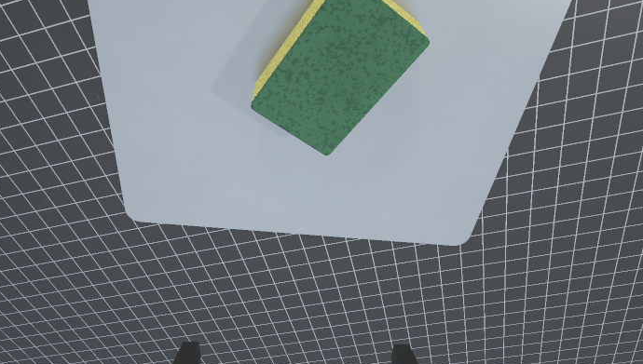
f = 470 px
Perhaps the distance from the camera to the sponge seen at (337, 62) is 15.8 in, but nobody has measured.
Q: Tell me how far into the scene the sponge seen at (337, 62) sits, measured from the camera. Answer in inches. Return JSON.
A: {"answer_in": 12.4}
